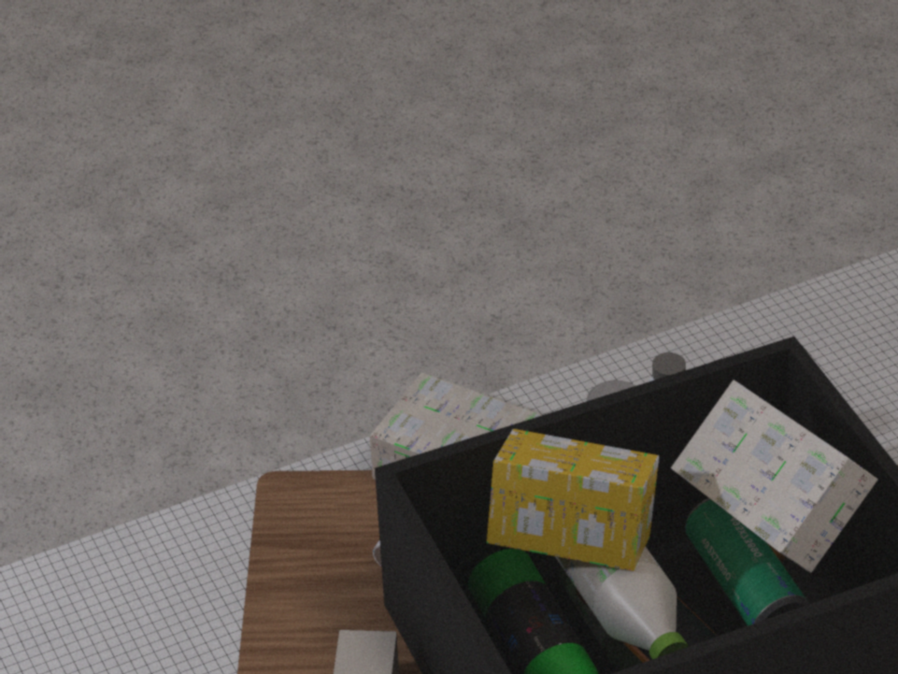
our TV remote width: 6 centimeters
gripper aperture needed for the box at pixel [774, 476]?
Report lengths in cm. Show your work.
Depth ≈ 204.2 cm
Edge pixels: (740, 521), (805, 429)
Apparent size = √((805 - 740)² + (521 - 429)²) = 113 px
Focal length ≈ 2490 px
Real size = depth · apparent size / focal length = 204.2 · 113 / 2490 = 9.3 cm
